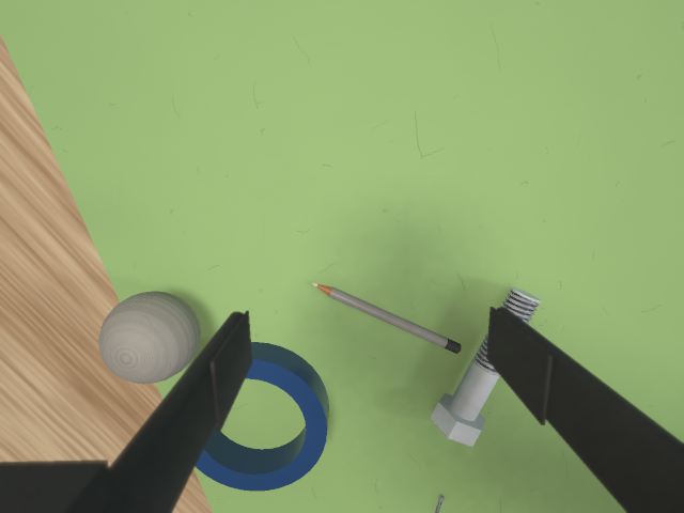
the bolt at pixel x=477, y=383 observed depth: 0.24 metres.
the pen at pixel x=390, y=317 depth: 0.25 metres.
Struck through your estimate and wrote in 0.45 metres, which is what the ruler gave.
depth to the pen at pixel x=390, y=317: 0.45 metres.
